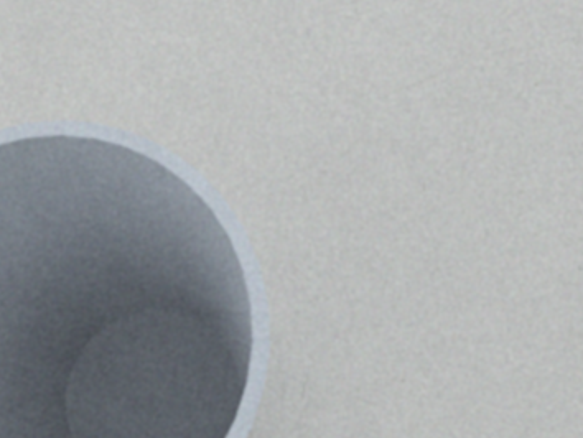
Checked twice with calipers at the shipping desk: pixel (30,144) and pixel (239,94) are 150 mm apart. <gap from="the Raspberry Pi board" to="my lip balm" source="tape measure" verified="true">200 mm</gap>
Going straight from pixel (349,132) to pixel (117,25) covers 99 mm.
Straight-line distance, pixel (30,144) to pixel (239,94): 150 mm.
